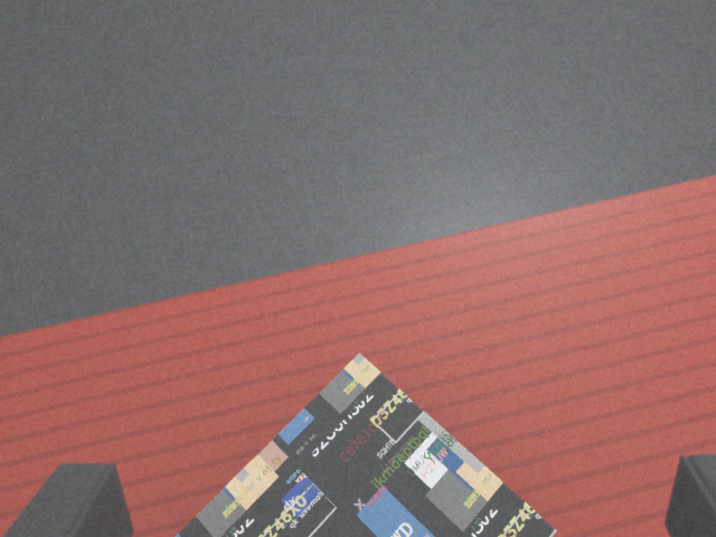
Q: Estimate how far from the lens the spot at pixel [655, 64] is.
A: It's about 65.7 inches away.
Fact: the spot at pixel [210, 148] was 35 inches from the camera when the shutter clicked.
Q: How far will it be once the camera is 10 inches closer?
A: Going by the figure you gave, it's 25 inches.
